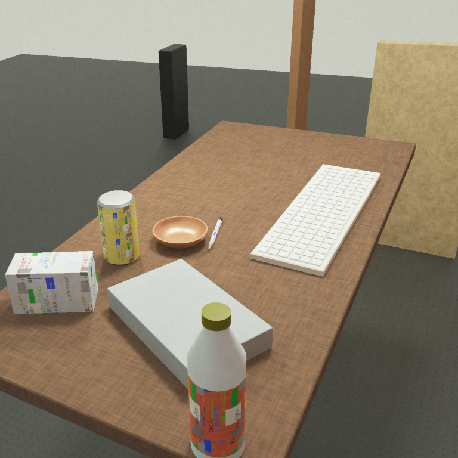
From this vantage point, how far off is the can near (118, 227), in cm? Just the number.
95.7
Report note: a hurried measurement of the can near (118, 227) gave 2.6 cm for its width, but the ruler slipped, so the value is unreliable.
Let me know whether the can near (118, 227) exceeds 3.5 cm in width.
Yep
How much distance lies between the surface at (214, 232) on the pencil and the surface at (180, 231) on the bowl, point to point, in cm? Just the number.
6.8
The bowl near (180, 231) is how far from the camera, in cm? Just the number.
108.4
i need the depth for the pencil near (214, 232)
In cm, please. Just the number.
106.4
